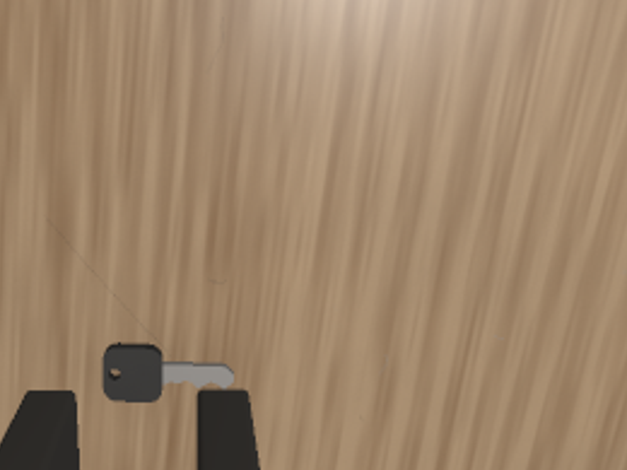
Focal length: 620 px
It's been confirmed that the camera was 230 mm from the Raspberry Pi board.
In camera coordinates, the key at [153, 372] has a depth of 201 mm.
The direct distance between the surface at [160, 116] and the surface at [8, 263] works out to 69 mm.
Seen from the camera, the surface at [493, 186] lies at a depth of 201 mm.
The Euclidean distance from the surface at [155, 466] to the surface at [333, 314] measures 82 mm.
